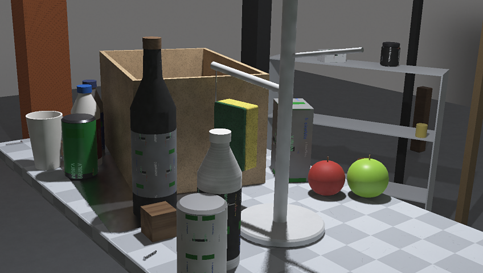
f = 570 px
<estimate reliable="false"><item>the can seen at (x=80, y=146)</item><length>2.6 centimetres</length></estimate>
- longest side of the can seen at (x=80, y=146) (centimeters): 12.9
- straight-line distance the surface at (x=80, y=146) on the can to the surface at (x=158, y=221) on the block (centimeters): 31.4
